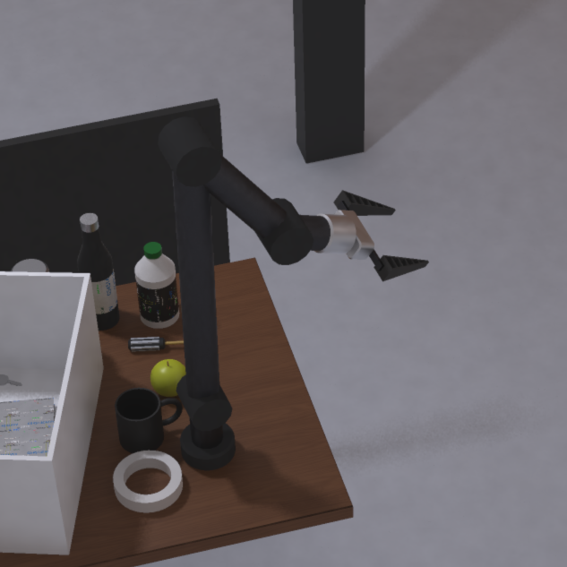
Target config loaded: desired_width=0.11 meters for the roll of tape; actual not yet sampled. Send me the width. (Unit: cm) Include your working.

Depth ≈ 274.4 cm
Endpoints: (113, 481), (182, 481)
Apparent size = 182 − 113 = 69 px
Focal length ≈ 1740 px
Physical size = depth × apparent size ÷ focal length = 274.4 × 69 ÷ 1740 = 10.9 cm
